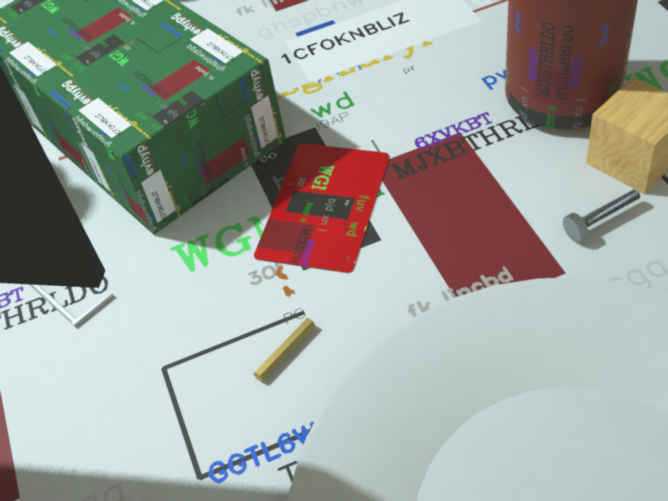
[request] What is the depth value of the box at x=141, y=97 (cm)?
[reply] 47.1
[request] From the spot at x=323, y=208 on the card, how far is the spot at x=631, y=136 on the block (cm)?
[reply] 16.2
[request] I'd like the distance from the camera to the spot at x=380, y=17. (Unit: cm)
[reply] 58.8
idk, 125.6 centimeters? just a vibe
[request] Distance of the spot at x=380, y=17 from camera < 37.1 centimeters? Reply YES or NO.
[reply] NO
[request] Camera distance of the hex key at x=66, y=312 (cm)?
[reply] 46.2
